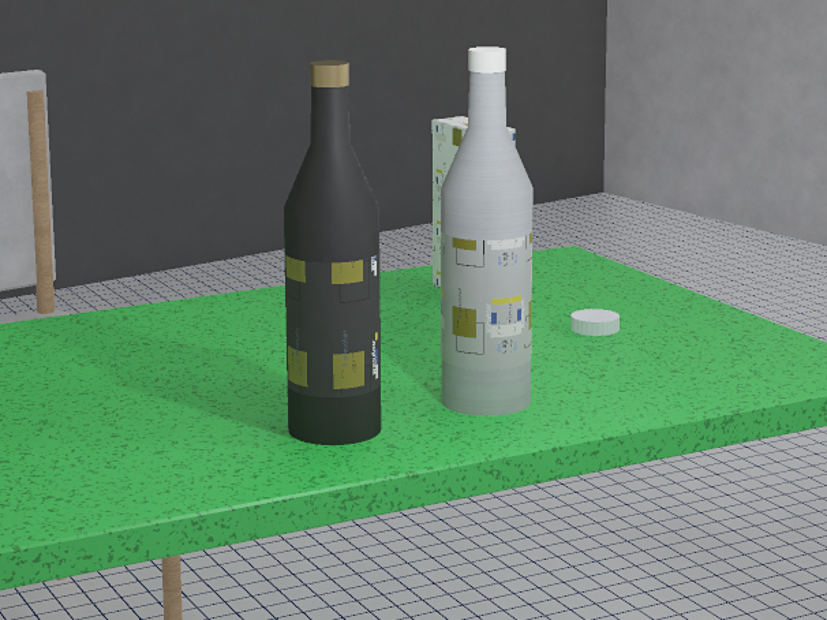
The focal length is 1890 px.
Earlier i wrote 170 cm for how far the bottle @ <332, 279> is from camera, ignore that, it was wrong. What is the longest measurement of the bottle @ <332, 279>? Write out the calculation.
Distance: about 148.2 cm
Endpoints: (328, 60), (335, 444)
Span in the image = sqrt((335 - 328)^2 + (444 - 60)^2) = 384 px
Real span = distance * span in the image / focal length = 148.2 * 384 / 1890 = 30.1 cm
